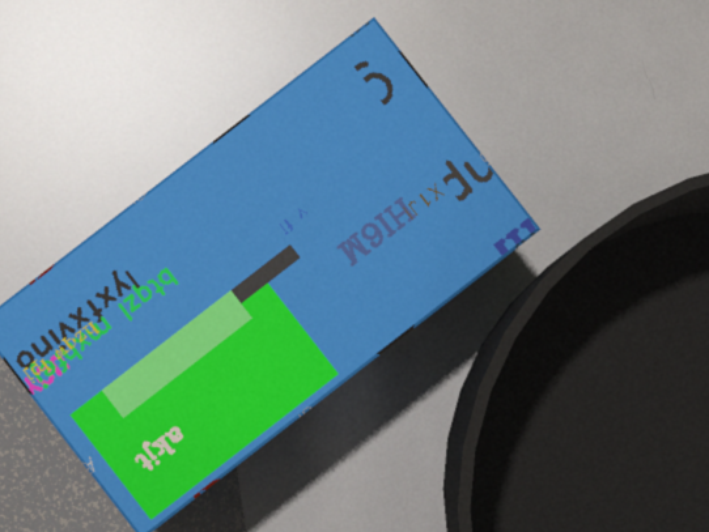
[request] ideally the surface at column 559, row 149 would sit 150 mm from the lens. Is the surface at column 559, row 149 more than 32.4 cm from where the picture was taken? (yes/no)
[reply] Yes
